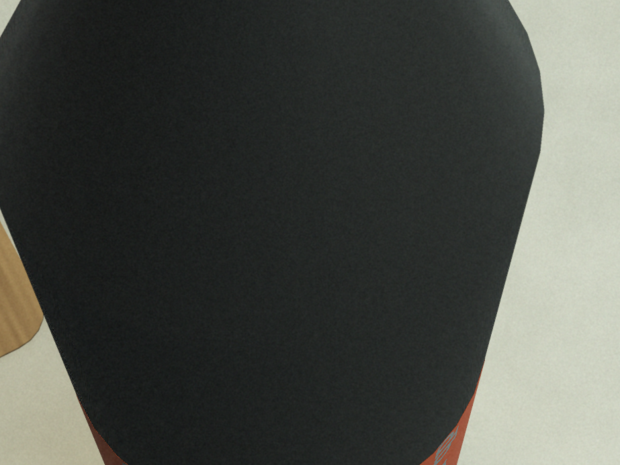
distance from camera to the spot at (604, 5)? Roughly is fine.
20 inches
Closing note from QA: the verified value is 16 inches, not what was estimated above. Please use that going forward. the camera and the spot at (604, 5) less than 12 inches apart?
No
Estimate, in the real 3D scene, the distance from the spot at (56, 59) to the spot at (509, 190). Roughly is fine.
2 inches
